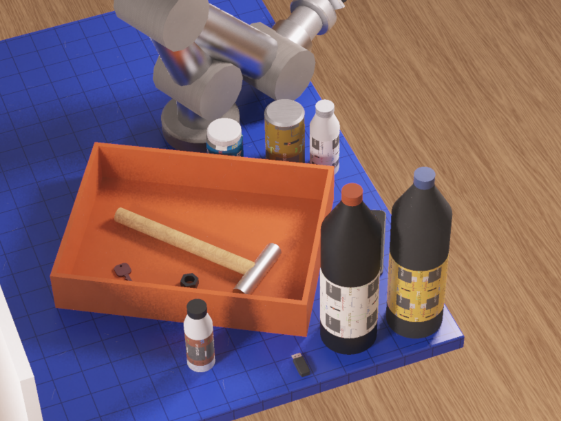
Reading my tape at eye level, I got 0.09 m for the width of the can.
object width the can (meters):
0.09
